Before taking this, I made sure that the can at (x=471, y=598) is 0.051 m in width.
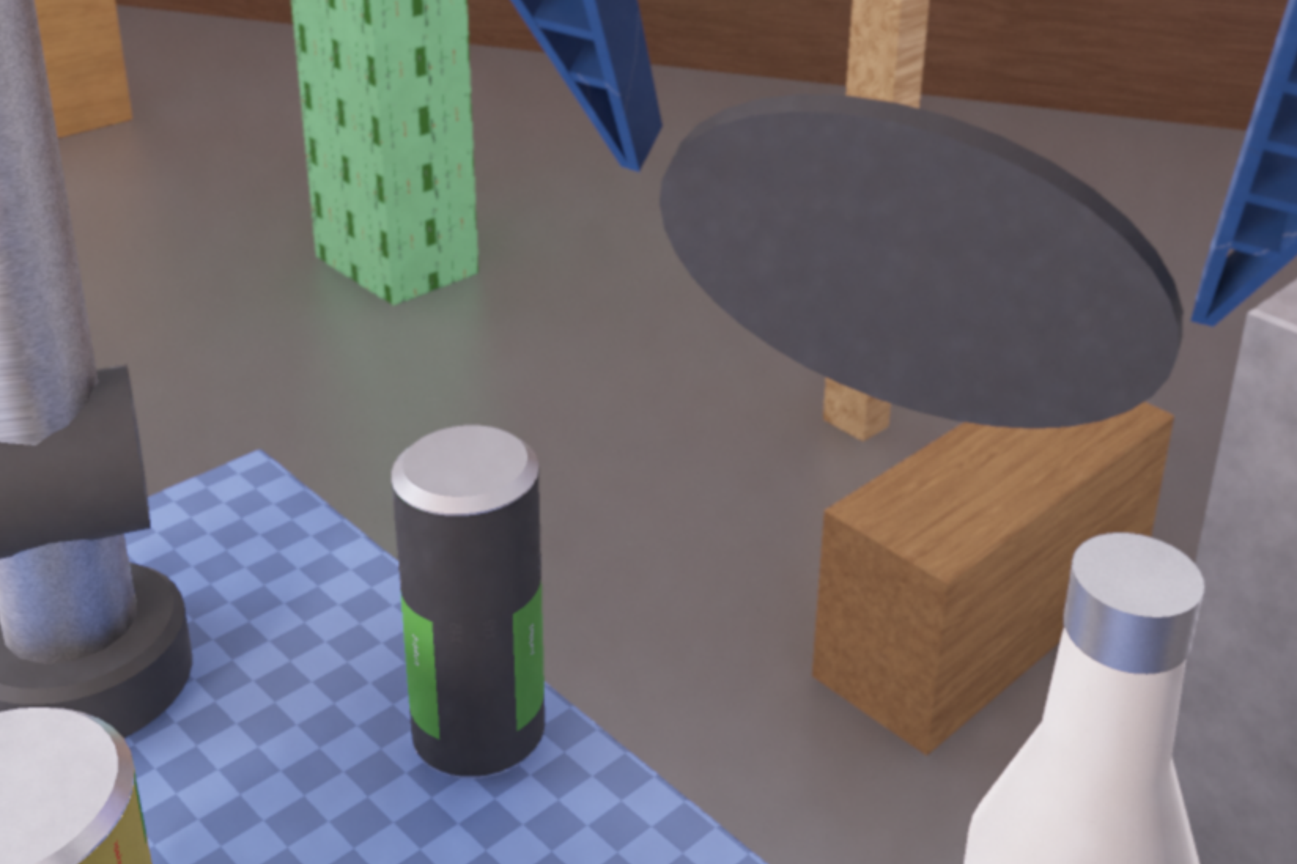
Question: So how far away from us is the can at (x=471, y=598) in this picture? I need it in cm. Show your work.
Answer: True span = 5.1 cm (as stated)
Endpoints: (401, 603), (541, 600)
Span in pixels = √((541 − 401)² + (603 − 600)²) = 140 px
Focal length ≈ 1490 px
Distance = focal length × true span ÷ span in pixels = 1490 × 5.1 ÷ 140 = 54.3 cm
